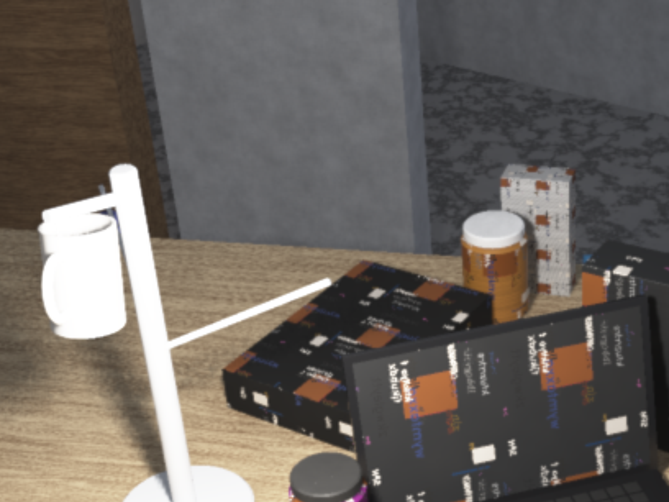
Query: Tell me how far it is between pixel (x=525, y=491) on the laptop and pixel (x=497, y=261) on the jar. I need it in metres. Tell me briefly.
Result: Just about 0.37 m.
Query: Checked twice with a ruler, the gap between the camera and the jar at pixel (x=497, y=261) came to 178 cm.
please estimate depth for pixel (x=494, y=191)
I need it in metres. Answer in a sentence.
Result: The camera is 4.12 m from pixel (x=494, y=191).
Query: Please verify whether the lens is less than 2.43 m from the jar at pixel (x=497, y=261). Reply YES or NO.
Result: YES
